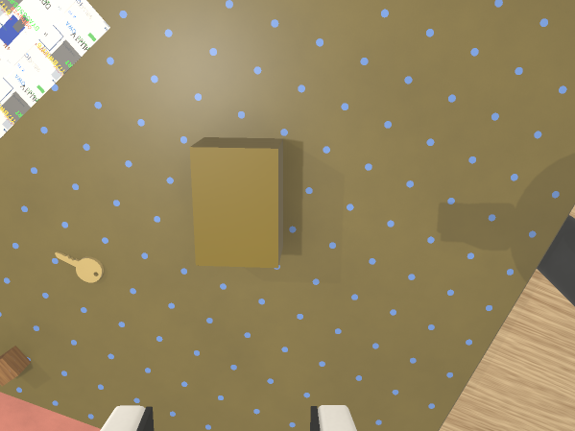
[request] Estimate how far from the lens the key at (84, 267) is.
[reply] Around 43.6 cm.
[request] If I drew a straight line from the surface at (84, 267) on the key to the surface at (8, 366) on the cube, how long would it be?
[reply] Around 11.5 cm.
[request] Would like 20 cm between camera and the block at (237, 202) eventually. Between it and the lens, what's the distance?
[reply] Around 36.6 cm.
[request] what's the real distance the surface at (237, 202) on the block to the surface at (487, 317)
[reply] Around 23.3 cm.
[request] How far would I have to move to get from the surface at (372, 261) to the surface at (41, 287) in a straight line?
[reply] Around 28.7 cm.
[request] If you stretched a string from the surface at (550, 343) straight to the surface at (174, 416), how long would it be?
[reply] Around 118.7 cm.
